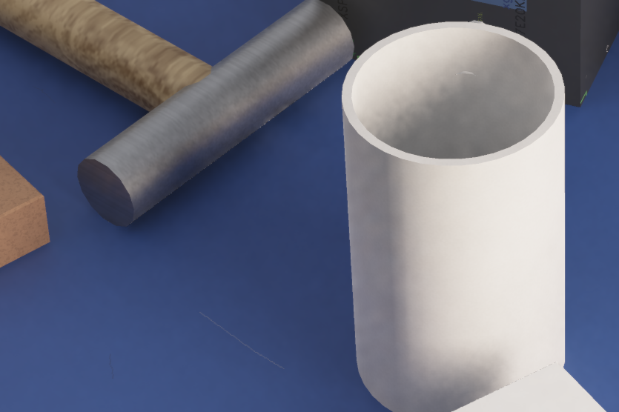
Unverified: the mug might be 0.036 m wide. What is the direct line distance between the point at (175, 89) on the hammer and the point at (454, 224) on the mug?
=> The distance is about 0.185 m.
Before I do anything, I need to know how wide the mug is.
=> The mug: about 0.067 m.
